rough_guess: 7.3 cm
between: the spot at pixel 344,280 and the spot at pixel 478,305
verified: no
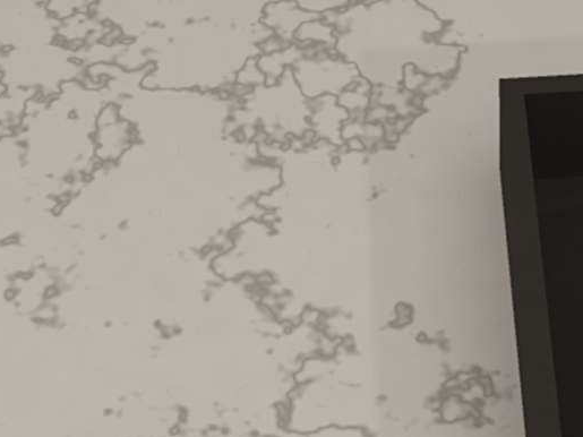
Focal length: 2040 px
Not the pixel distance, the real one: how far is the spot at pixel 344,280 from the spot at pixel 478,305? about 7.6 cm
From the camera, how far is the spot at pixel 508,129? about 108.8 cm
